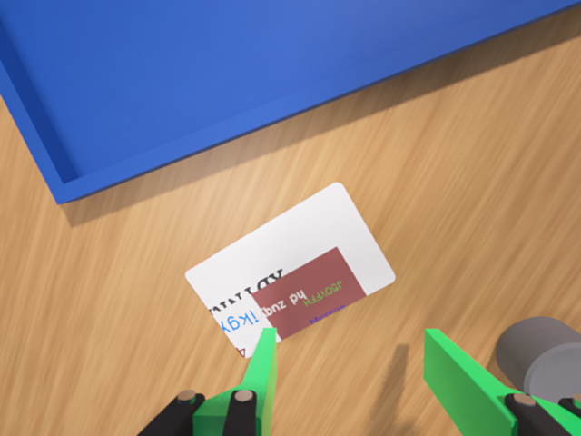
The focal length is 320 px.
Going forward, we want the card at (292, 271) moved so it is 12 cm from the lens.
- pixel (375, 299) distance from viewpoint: 15 cm
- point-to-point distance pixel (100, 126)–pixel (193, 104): 4.3 cm
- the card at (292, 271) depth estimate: 14.8 cm
